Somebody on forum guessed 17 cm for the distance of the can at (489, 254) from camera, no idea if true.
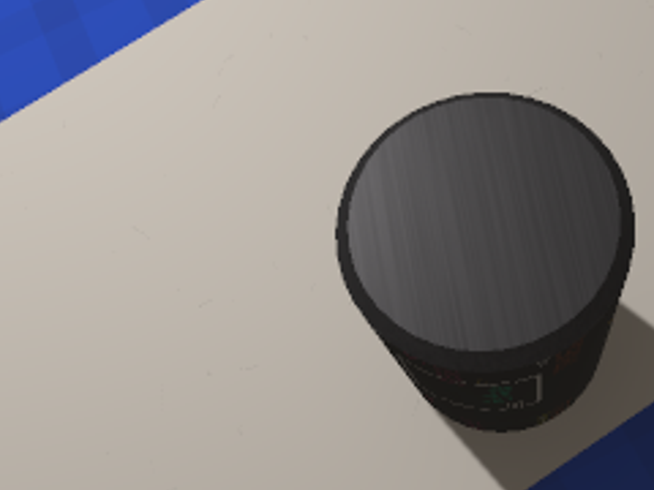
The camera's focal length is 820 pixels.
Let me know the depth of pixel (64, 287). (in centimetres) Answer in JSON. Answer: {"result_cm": 34.6}
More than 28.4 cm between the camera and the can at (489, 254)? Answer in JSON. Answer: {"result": false}
